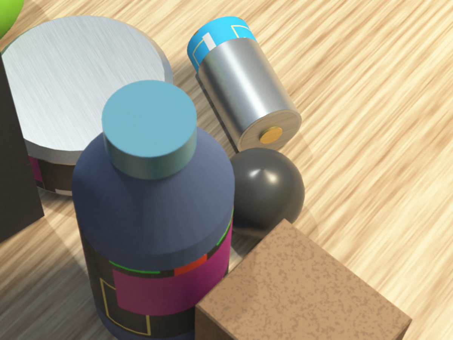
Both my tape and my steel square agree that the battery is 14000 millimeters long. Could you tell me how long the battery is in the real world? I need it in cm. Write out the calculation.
14000 millimeters can't be right, so I'll go by the picture.
Distance from the camera ~ 43.1 cm
Edge pixels: (210, 21), (277, 148)
Size in pixels = sqrt((277 - 210)**2 + (148 - 21)**2) = 144 px
Focal length ~ 910 px
Real size = distance from the camera * size in pixels / focal length = 43.1 * 144 / 910 = 6.8 cm
